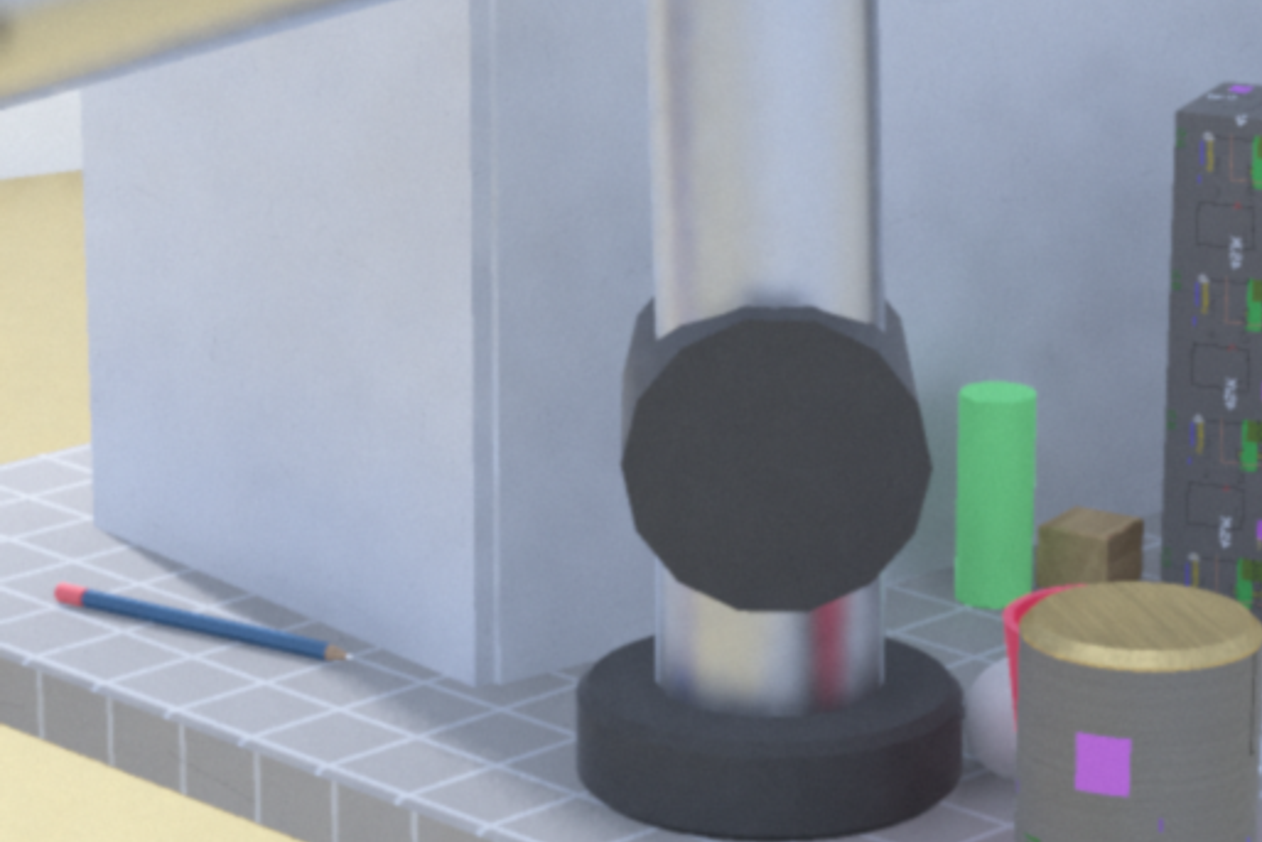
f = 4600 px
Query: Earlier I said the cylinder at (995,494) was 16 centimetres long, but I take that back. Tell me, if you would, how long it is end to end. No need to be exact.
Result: about 9 centimetres
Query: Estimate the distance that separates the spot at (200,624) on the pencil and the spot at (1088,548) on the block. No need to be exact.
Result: about 34 centimetres
